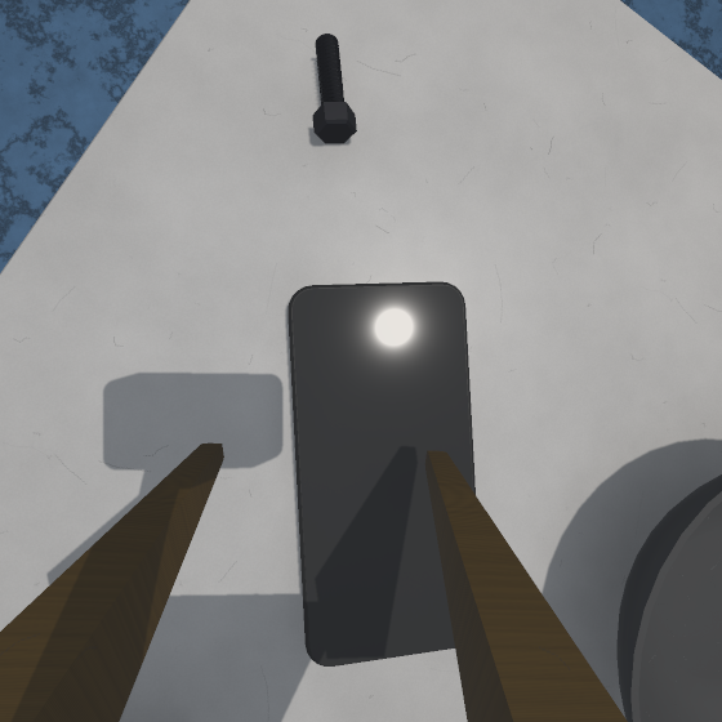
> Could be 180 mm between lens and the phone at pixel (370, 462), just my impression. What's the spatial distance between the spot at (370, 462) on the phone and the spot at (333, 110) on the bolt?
About 143 mm
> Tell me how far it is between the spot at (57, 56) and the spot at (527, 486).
About 1242 mm
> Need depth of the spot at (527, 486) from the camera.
About 173 mm
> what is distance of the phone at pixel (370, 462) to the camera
About 156 mm
